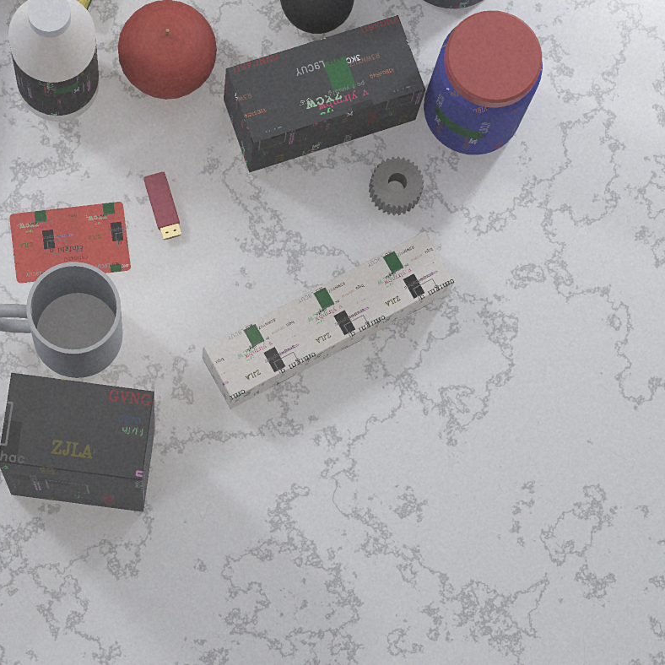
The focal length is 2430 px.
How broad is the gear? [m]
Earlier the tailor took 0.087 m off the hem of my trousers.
0.04 m
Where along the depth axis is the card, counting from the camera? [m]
1.83 m
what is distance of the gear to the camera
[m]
1.84 m
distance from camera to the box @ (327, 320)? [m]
1.79 m
